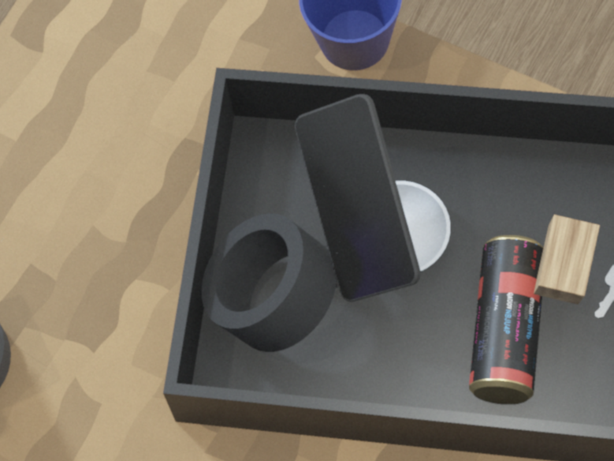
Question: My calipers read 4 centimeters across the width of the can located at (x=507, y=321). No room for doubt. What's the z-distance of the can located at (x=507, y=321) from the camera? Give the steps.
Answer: Real size = 4.0 cm (from the question)
Edge pixels: (476, 317), (539, 322)
Apparent size = sqrt((539 - 476)**2 + (322 - 317)**2) = 63 px
Focal length ~ 1940 px
Depth = focal length * real size / apparent size = 1940 * 4.0 / 63 = 123.2 cm
